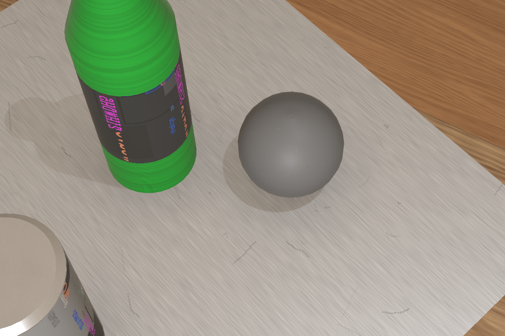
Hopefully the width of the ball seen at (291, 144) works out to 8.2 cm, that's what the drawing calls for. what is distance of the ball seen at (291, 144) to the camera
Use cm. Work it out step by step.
Real size ≈ 6.4 cm
Edge pixels: (238, 138), (342, 150)
Size in the image = √((342 - 238)² + (150 - 138)²) = 105 px
Focal length ≈ 910 px
Depth = focal length × real size / size in the image = 910 × 6.4 / 105 = 55.5 cm
